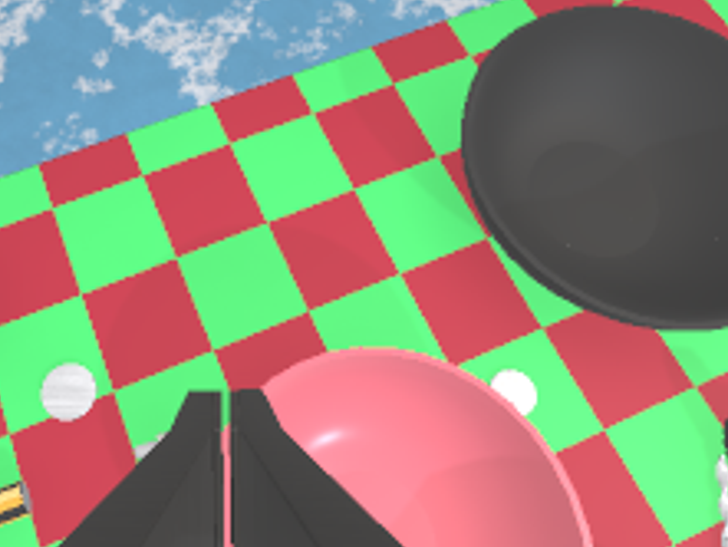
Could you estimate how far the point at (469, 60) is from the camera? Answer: 41.1cm from the camera.
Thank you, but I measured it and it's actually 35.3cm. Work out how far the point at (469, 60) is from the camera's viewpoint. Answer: 35.3cm.
